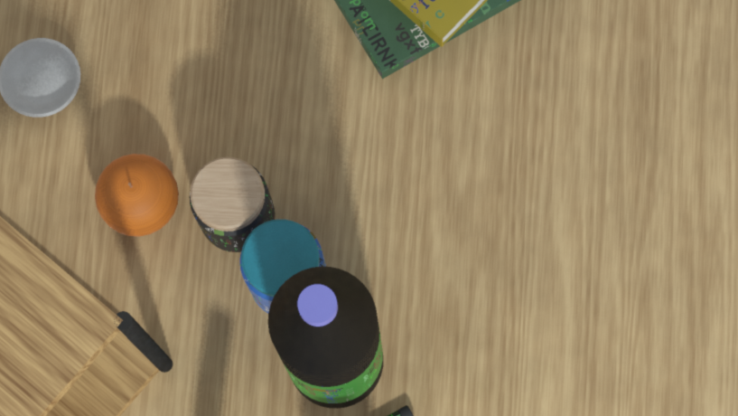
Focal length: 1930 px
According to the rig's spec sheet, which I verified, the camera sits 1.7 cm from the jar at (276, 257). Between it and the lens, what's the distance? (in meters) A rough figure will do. I think there's been a mix-up: it looks like 1.7 m, not 1.7 cm.
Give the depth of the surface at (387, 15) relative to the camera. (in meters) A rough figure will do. 1.8 m
